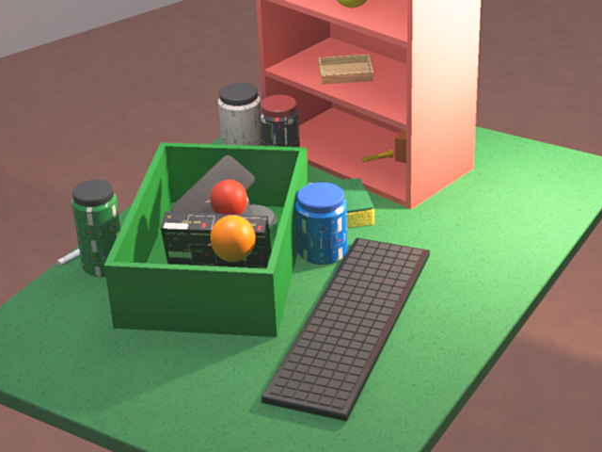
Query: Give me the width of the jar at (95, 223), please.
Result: 0.2 ft or so.
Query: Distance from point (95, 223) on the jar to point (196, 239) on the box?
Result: Close to 0.5 ft.
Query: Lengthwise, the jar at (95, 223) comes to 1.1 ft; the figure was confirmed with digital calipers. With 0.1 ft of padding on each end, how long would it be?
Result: That comes to 1.3 ft.
